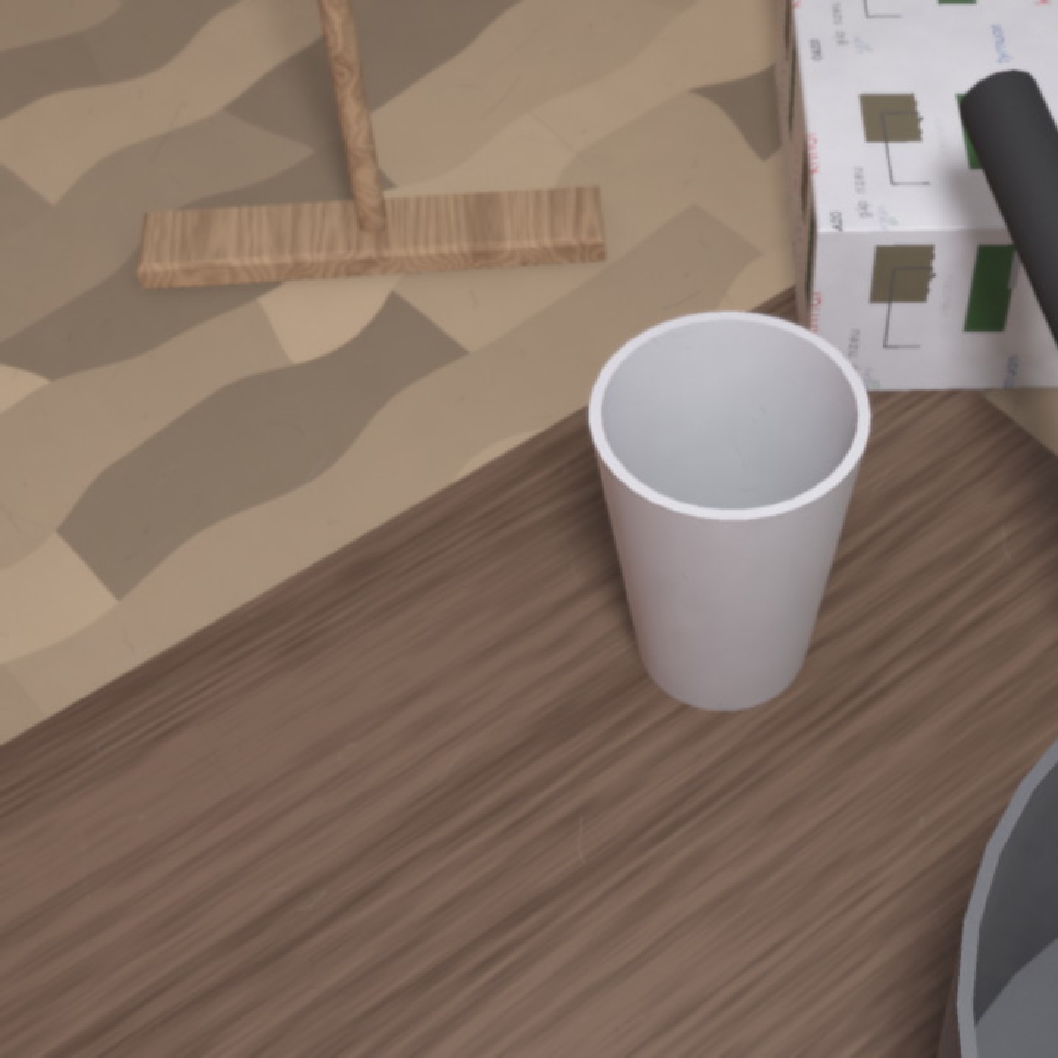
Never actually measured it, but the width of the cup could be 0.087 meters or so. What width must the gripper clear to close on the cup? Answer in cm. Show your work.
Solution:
Distance from the camera ≈ 46.4 cm
Edges: (601, 474), (837, 541)
Apparent size = √((837 − 601)² + (541 − 474)²) = 245 px
Focal length ≈ 1830 px
Physical size = distance from the camera × apparent size / focal length = 46.4 × 245 / 1830 = 6.2 cm
